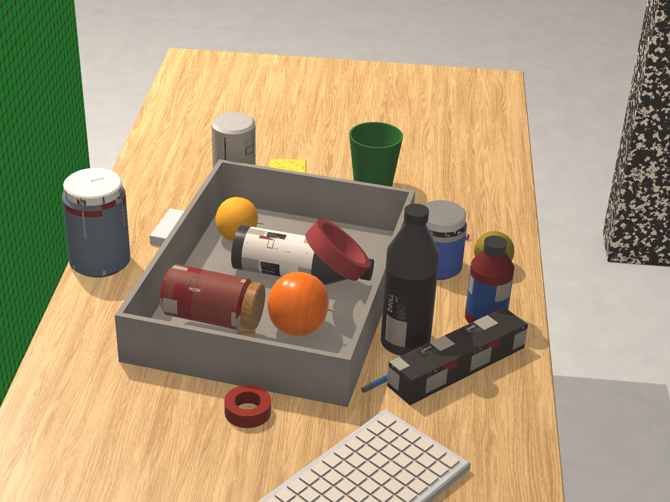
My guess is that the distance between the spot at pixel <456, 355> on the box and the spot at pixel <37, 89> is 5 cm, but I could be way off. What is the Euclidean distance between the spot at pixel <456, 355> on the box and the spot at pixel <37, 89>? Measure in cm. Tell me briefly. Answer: Roughly 98 cm in a straight line.
